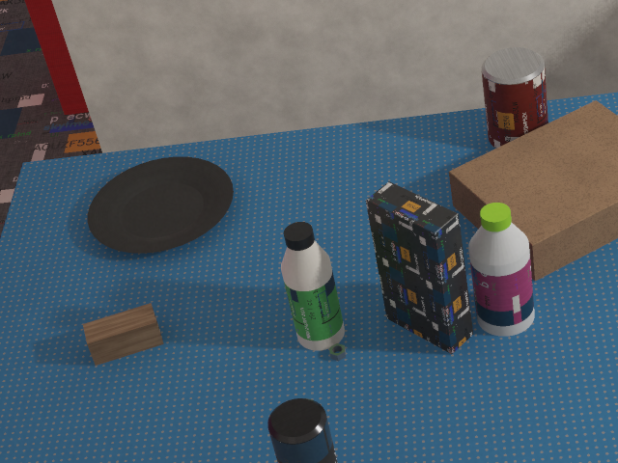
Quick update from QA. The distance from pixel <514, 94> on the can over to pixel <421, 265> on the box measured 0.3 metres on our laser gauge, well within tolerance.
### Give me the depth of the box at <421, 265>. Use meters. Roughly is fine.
1.2 metres.

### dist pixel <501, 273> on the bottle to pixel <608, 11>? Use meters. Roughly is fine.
0.7 metres.

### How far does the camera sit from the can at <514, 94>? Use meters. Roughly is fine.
1.5 metres.

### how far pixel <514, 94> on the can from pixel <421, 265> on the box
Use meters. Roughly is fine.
0.3 metres.

